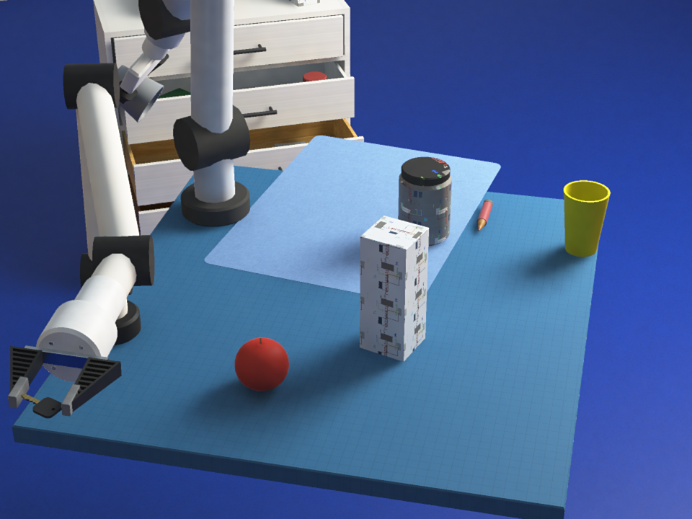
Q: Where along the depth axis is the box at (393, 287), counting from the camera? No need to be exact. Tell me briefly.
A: Close to 181cm.
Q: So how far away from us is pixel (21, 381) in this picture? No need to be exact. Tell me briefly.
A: 137cm, roughly.
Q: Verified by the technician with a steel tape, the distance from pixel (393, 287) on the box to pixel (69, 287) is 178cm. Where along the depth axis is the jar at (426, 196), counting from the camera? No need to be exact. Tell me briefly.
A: 208cm.
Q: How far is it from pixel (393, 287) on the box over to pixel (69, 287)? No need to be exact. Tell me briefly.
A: Straight line: 178cm.
